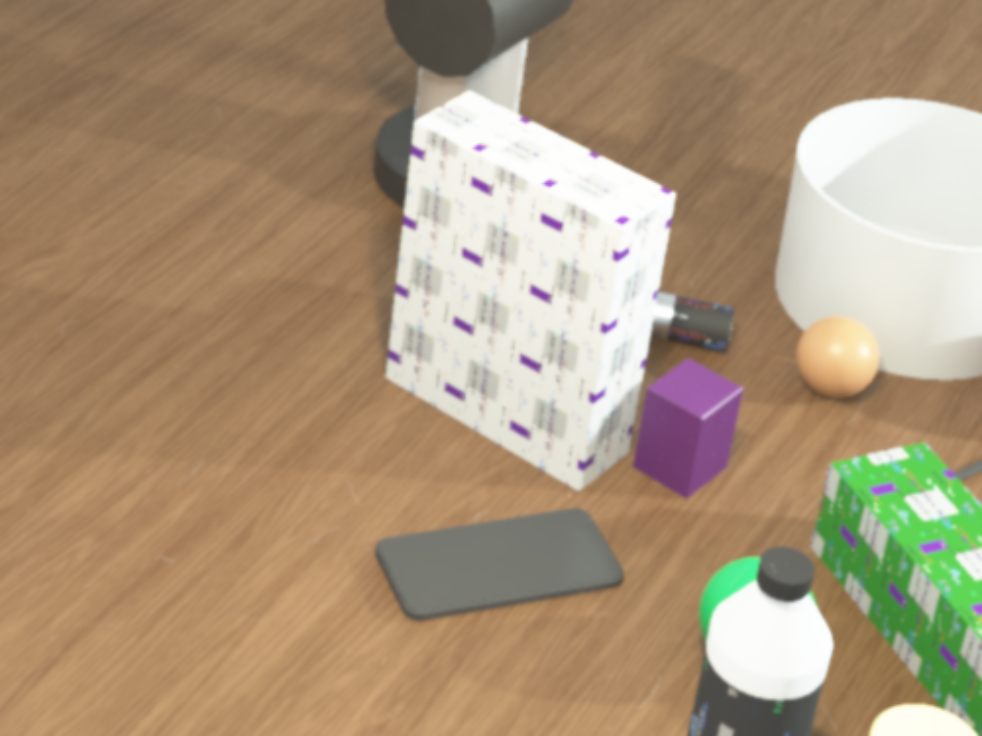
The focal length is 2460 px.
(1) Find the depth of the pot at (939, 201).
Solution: About 1.9 meters.
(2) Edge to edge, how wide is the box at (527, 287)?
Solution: About 0.18 meters.
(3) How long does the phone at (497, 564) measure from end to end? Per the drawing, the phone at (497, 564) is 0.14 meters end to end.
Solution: 0.14 meters.
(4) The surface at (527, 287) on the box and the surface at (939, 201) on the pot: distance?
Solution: About 0.45 meters.
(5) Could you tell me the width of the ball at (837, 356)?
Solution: About 0.05 meters.
